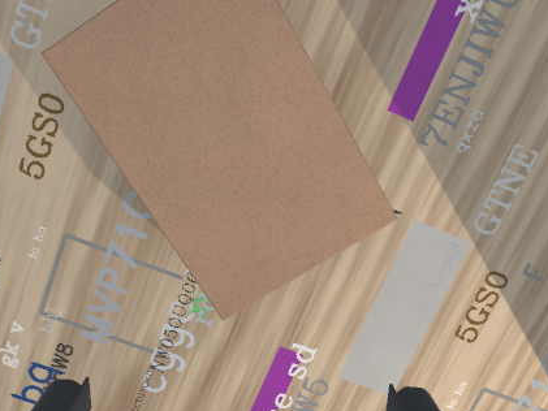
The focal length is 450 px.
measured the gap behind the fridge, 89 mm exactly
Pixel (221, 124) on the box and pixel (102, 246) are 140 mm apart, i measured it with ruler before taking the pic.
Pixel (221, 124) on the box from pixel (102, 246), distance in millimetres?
I'll go with the given 140 mm.
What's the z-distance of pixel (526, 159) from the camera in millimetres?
The depth is 333 mm.
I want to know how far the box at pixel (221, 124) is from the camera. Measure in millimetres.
That's 250 mm.
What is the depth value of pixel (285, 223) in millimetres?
The depth is 263 mm.
